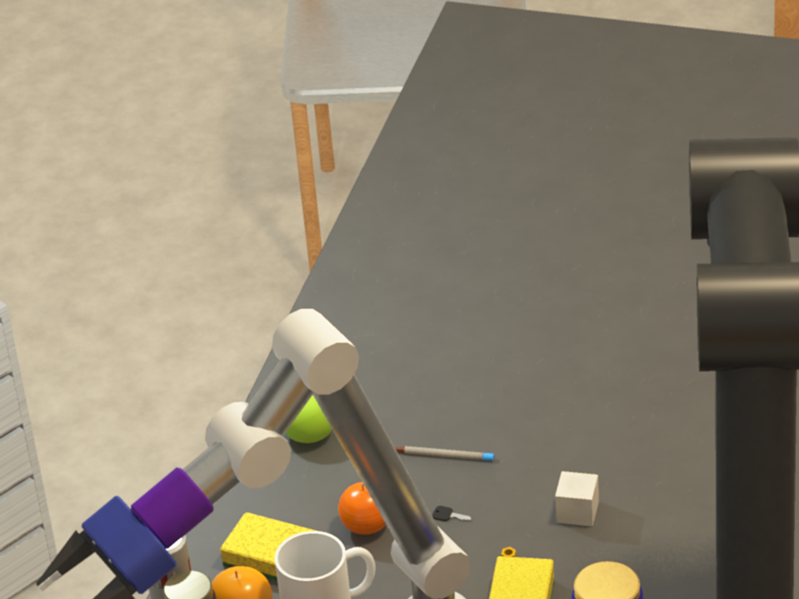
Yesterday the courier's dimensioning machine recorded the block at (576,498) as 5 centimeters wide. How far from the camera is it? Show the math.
Real span = 5.0 cm (as stated)
Opposite edges: (555, 496), (598, 500)
Apparent span = √((598 - 555)² + (500 - 496)²) = 43 px
Focal length ≈ 2870 px
Depth = focal length · real span / apparent span = 2870 · 5.0 / 43 = 333.7 cm
